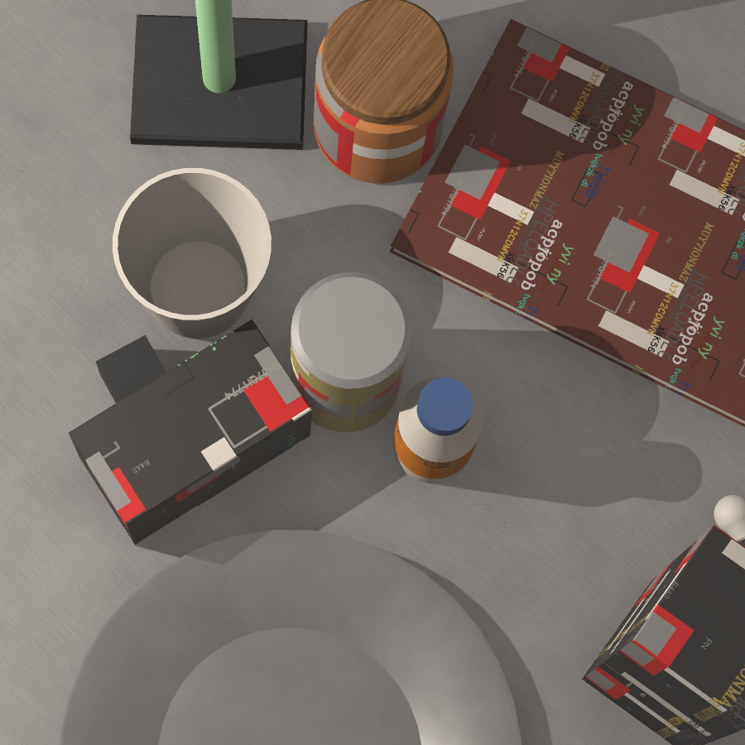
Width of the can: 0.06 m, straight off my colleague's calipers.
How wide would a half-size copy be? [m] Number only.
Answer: 0.03
